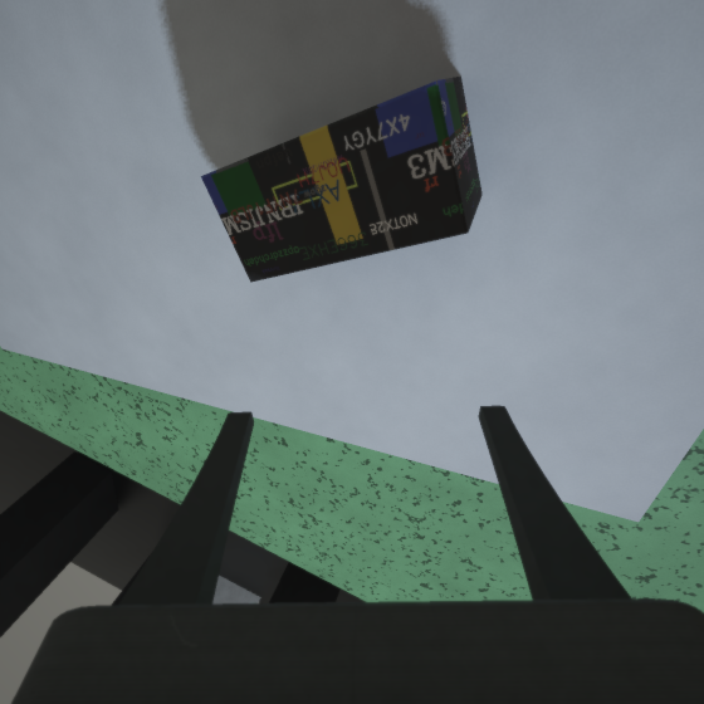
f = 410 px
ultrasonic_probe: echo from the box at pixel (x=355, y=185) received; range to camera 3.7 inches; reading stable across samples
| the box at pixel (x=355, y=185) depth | 3.7 inches |
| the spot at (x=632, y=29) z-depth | 3.6 inches |
